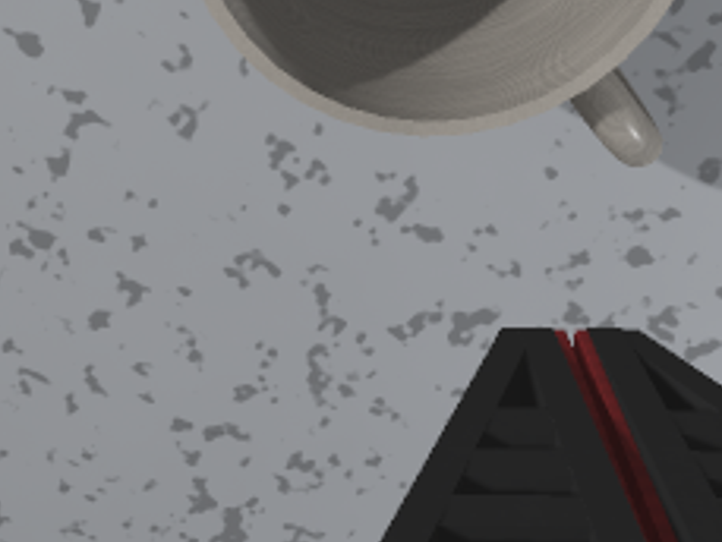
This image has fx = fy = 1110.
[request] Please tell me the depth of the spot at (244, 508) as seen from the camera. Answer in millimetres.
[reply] 363 millimetres
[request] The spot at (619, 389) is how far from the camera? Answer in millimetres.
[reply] 94 millimetres
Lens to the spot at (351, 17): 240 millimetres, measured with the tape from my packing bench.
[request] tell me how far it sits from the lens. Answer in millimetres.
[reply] 240 millimetres
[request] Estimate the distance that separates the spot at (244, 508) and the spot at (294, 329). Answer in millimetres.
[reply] 71 millimetres
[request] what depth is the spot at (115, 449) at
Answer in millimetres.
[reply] 345 millimetres
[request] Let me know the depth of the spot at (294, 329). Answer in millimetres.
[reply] 323 millimetres
